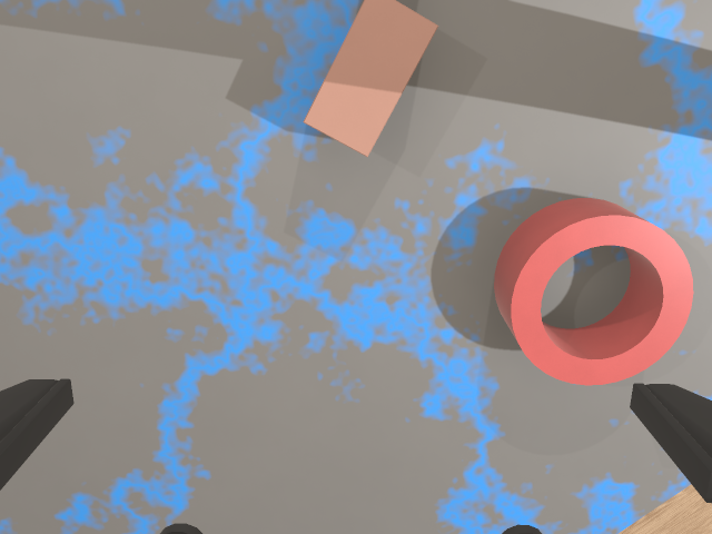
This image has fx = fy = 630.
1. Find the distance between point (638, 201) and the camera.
about 41.7 centimetres
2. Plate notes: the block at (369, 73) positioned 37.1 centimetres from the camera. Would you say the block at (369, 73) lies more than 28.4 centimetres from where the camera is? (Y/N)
Y
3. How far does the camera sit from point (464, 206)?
about 45.3 centimetres
